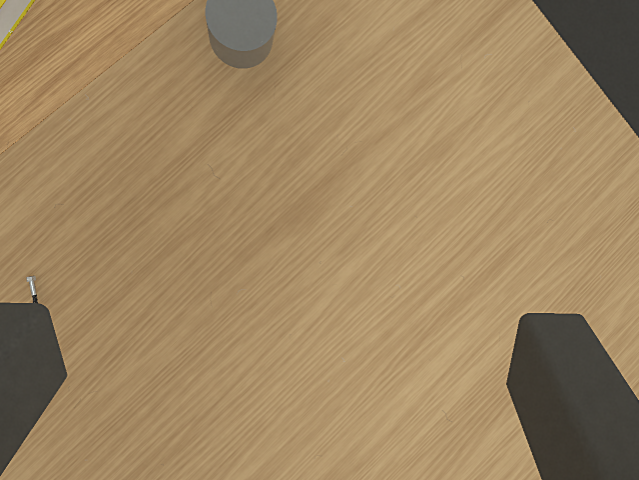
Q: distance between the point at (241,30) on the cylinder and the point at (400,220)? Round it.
Close to 16cm.
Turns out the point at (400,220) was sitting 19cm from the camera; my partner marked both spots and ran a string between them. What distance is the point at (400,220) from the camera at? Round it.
From what you told me, 19cm.
